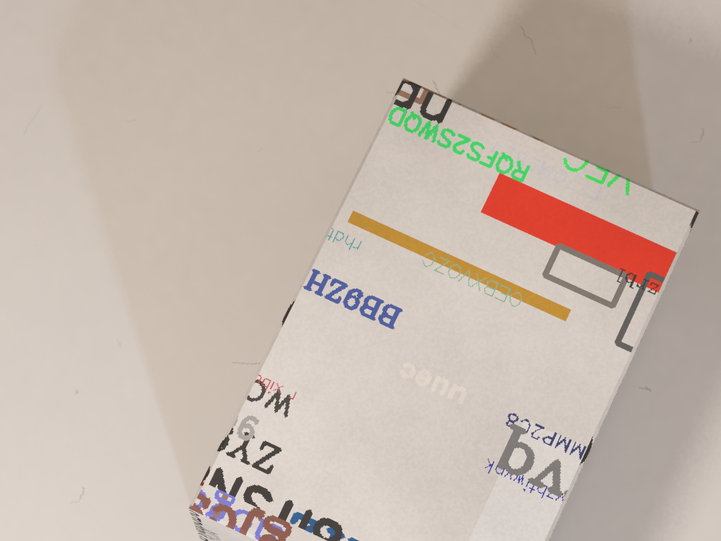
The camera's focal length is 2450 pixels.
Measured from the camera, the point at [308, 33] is 65.6 cm away.
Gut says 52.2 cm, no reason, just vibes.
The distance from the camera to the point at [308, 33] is 65.6 cm.
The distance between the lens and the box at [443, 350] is 56.3 cm.
